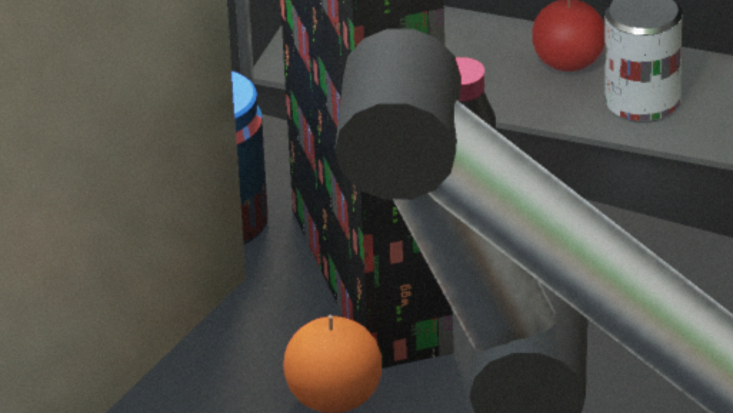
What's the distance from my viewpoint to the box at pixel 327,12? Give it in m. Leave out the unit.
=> 2.3
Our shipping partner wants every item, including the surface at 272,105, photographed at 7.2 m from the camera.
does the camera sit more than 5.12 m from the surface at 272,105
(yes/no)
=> no
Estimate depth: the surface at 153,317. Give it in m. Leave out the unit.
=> 2.39
